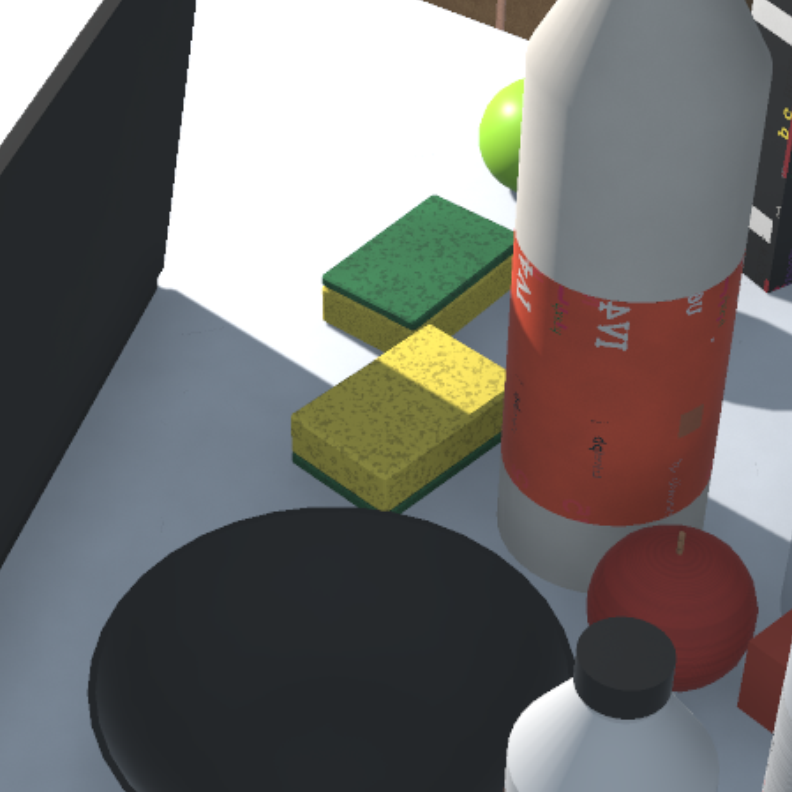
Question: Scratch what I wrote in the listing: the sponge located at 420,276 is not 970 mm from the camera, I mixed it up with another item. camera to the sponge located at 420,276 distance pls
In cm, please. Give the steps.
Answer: Physical size: about 9.3 cm
Endpoints: (350, 332), (498, 224)
Apparent size = sqrt((498 - 350)^2 + (332 - 224)^2) = 183 px
Focal length: about 2120 px
Depth = focal length * physical size / apparent size = 2120 * 9.3 / 183 = 107.7 cm
